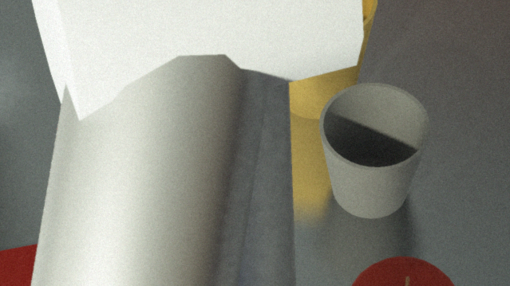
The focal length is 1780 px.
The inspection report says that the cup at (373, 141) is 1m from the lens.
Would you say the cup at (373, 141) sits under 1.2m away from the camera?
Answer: Yes
